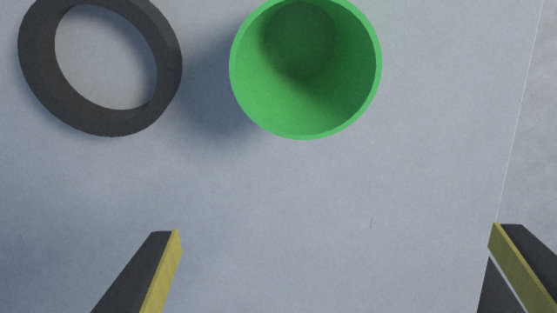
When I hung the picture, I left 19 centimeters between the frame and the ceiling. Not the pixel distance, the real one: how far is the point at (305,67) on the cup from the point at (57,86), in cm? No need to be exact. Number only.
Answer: 17
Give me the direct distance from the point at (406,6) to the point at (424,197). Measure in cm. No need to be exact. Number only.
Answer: 15
